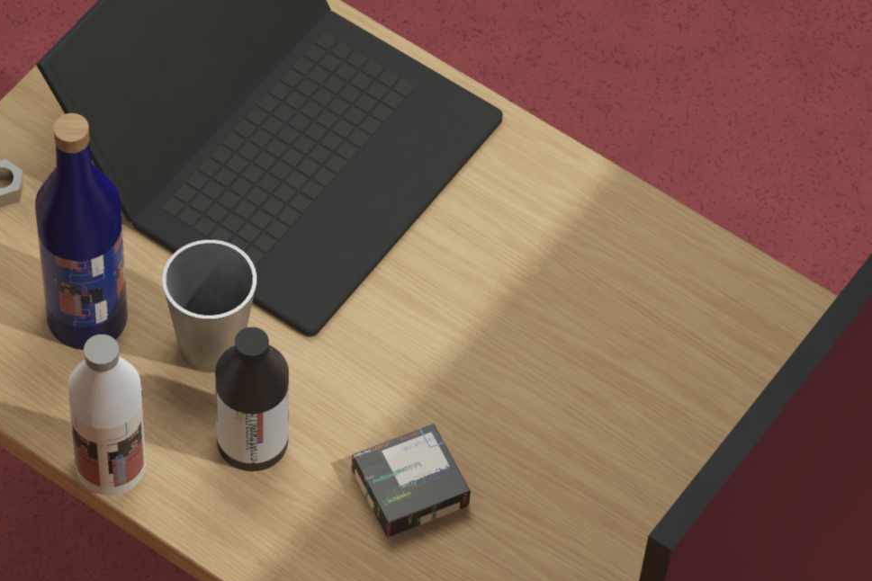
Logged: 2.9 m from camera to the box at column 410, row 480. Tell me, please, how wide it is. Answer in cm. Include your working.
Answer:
Distance from the camera = 290.0 cm (your figure)
Opposite edges: (366, 497), (454, 463)
Apparent size = sqrt((454 - 366)**2 + (497 - 463)**2) = 94 px
Focal length ~ 3250 px
Real size = distance from the camera * apparent size / focal length = 290.0 * 94 / 3250 = 8.4 cm
